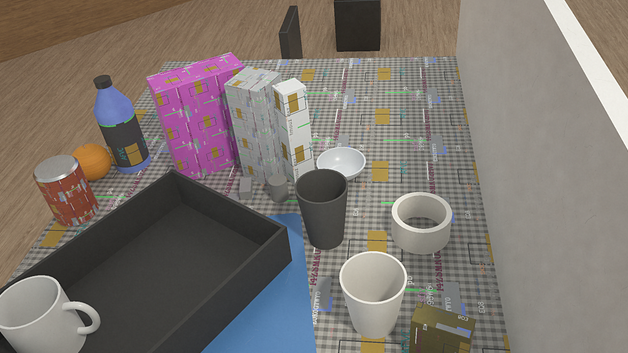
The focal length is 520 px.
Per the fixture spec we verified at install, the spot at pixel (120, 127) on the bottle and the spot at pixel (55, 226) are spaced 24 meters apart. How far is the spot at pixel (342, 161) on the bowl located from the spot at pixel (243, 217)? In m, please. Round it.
0.25 meters

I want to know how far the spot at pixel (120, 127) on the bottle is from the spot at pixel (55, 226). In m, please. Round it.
It looks closer to 0.21 meters, so I'd double-check that 24 meters.

